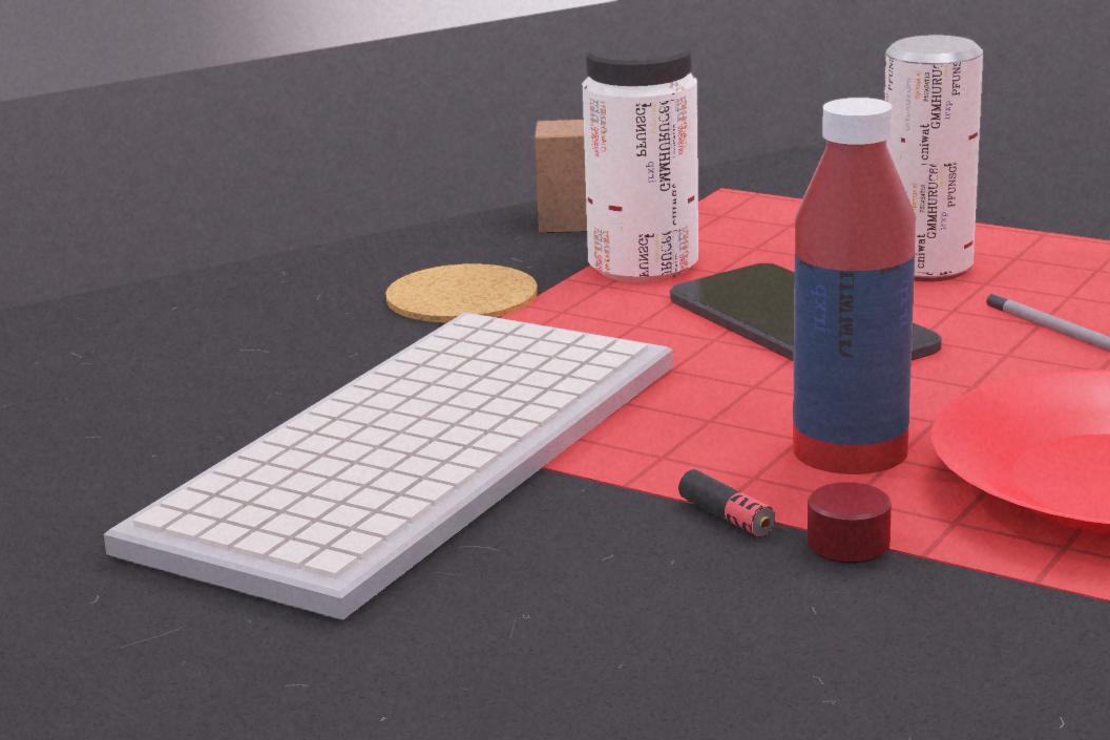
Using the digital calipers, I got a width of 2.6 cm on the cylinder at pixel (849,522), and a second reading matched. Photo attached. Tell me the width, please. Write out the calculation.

Physical size = 2.6 cm (your figure)
No estimate is needed, so the answer is 2.6 cm.
